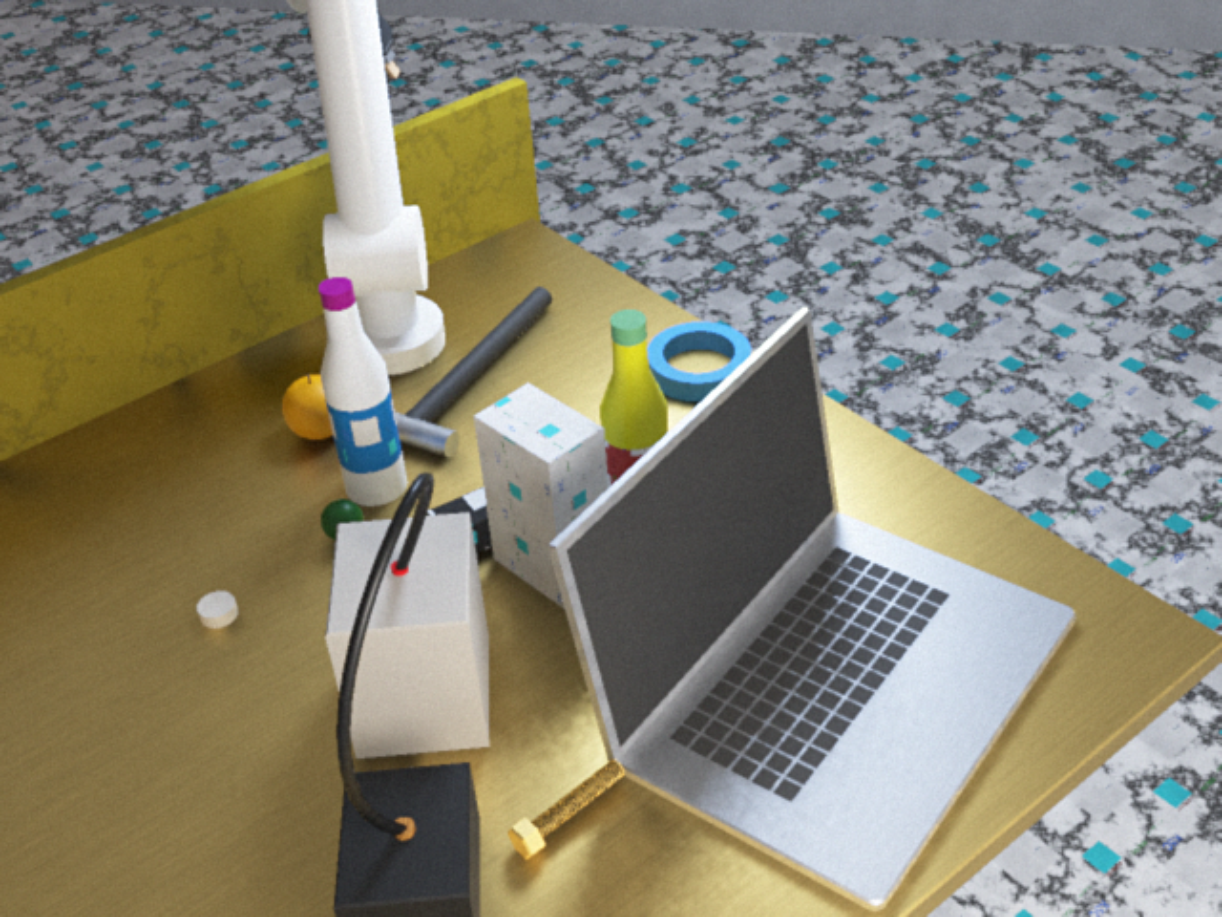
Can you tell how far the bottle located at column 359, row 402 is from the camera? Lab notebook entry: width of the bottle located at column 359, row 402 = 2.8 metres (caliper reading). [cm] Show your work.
2.8 metres can't be right, so I'll go by the picture.
True size ≈ 5.9 cm
Edges: (324, 397), (388, 384)
Size in the image = √((388 − 324)² + (397 − 384)²) = 65 px
Focal length ≈ 1500 px
Distance = focal length × true size ÷ size in the image = 1500 × 5.9 ÷ 65 = 136.2 cm
